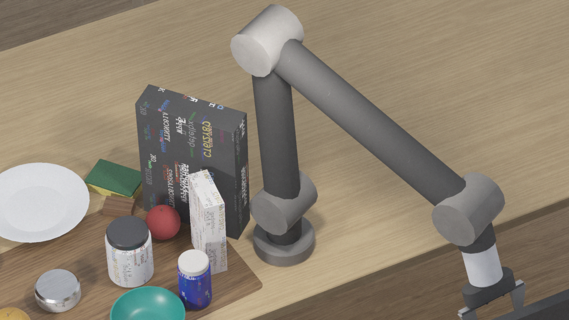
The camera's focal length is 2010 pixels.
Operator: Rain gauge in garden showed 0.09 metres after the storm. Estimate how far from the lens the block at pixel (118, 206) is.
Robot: 3.9 metres
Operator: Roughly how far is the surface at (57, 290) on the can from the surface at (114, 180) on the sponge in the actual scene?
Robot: 0.3 metres
